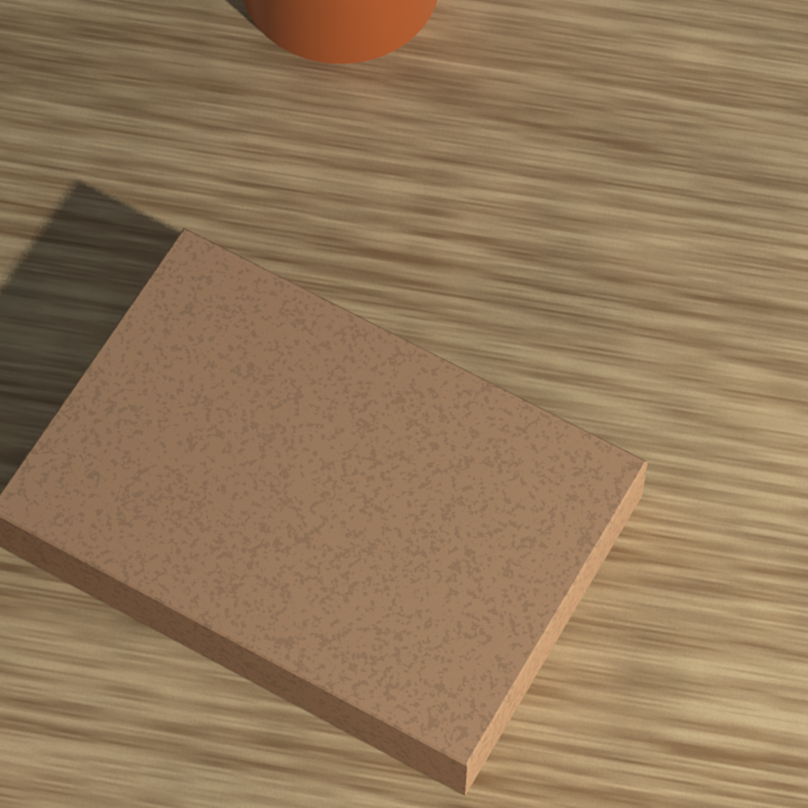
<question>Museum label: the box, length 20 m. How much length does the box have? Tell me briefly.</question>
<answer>I think there's been a mix-up: it looks like 20 centimetres, not 20 m.</answer>
